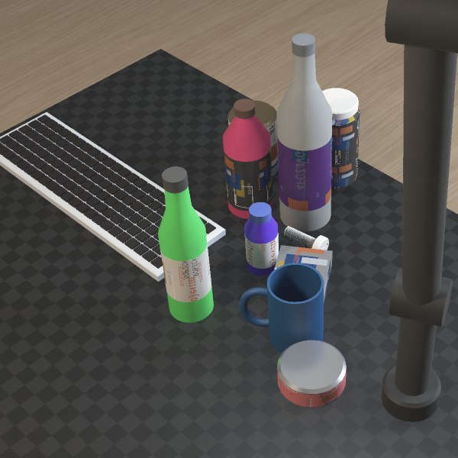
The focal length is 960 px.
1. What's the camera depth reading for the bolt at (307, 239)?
roughly 136.8 centimeters
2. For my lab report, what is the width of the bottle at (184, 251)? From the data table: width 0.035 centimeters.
0.035 centimeters can't be right. It looks like about 5.7 centimeters.
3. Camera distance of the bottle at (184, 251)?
roughly 119.6 centimeters
